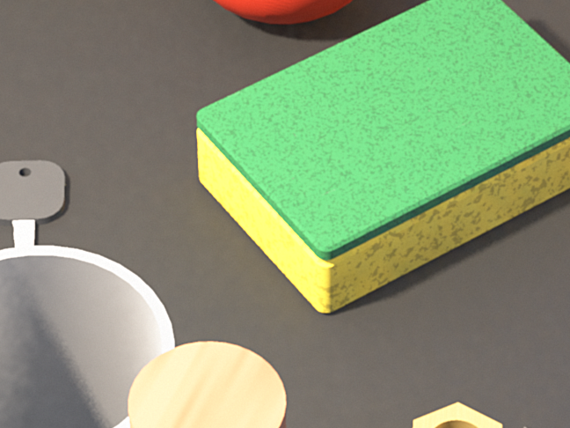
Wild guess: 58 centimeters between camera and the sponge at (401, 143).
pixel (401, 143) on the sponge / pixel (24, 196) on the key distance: 12 centimeters
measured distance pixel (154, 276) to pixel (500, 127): 12 centimeters
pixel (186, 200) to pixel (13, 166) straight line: 6 centimeters
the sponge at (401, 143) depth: 84 centimeters
